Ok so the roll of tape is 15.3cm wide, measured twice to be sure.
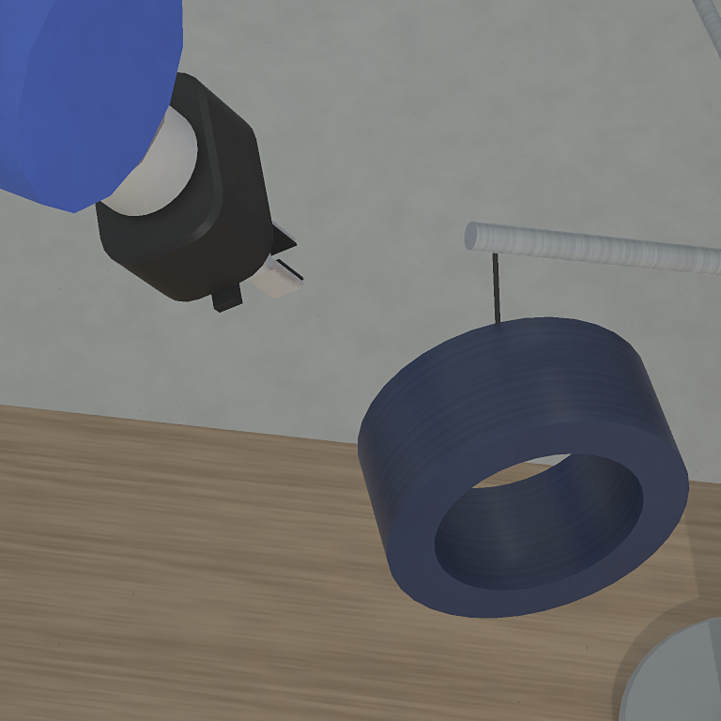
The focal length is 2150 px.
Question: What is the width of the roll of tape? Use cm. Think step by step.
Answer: True span = 15.3 cm (your figure)
No estimate is needed, so the answer is 15.3 cm.
